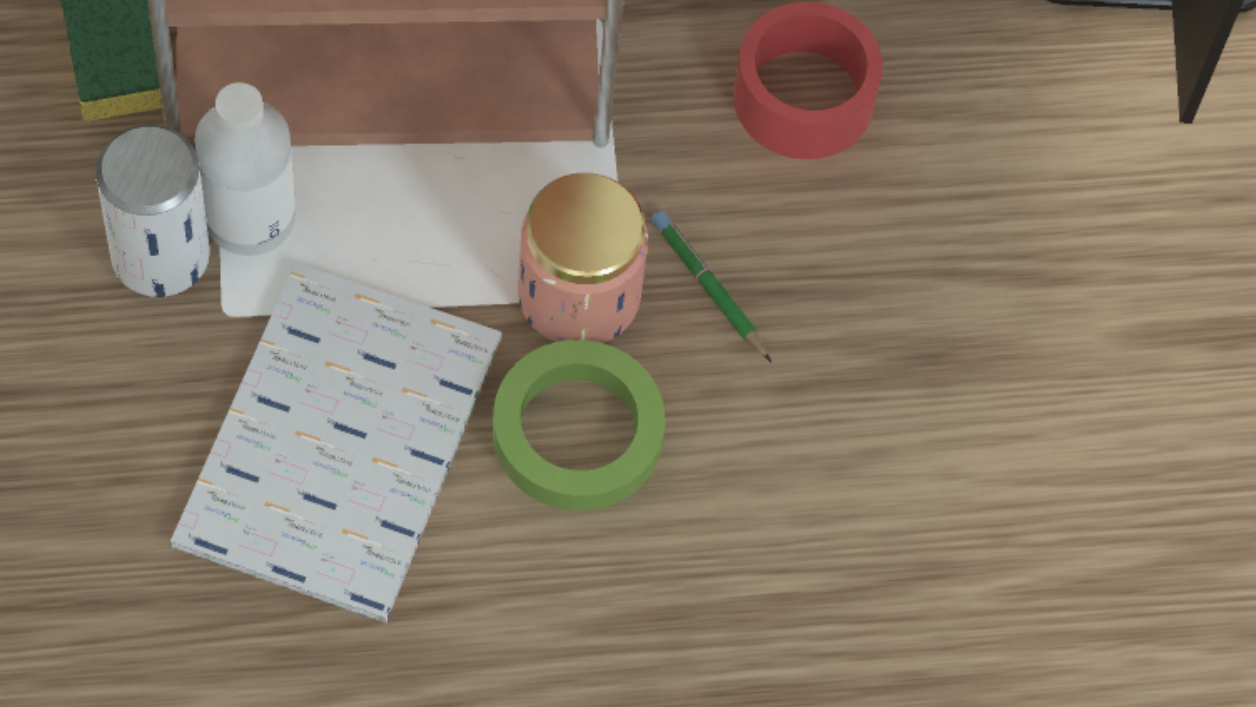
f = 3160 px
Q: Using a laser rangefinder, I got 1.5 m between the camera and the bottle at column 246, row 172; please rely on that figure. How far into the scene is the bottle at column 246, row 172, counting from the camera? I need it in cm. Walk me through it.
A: Distance ≈ 150.0 cm (as stated)
So the depth is 150.0 cm.
